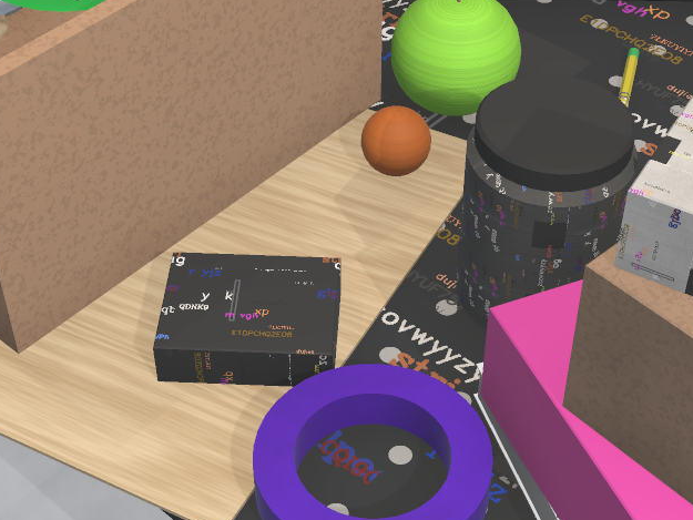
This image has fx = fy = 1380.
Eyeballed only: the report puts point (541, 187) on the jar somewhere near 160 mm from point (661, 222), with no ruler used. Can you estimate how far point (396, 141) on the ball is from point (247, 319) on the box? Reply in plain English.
The 3D distance between point (247, 319) on the box and point (396, 141) on the ball comes to 161 mm.
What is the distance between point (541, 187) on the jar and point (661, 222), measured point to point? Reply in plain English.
The straight-line distance between point (541, 187) on the jar and point (661, 222) is 159 mm.
